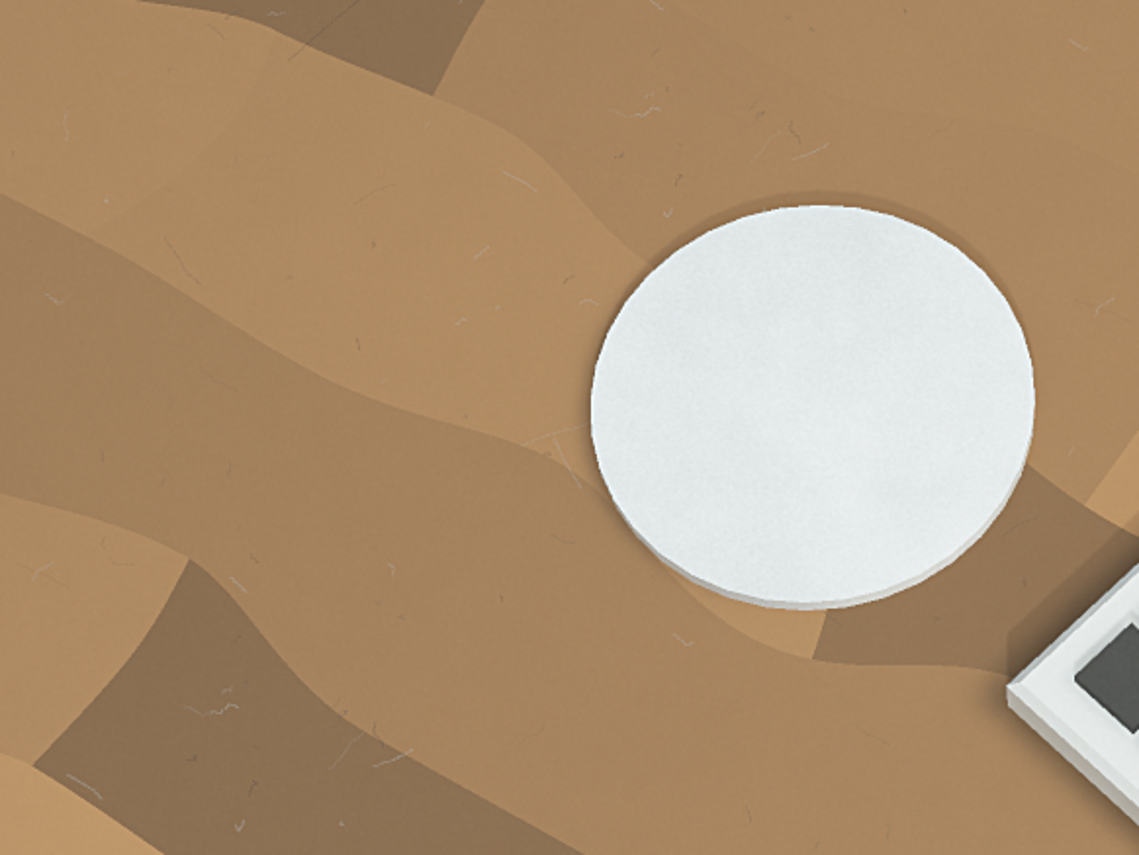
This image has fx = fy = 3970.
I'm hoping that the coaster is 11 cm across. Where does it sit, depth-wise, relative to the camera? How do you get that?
True size: about 9.2 cm
Edges: (592, 407), (1034, 407)
Size in the image = 1034 - 592 = 442 px
Distance = focal length * true size / size in the image = 3970 * 9.2 / 442 = 82.6 cm
